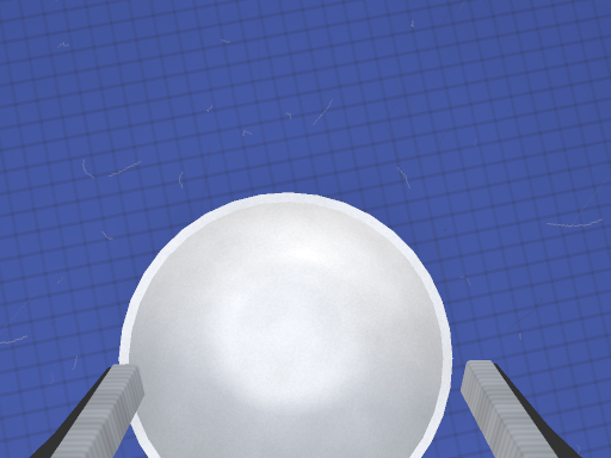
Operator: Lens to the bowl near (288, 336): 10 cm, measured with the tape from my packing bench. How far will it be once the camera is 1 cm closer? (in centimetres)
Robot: 9
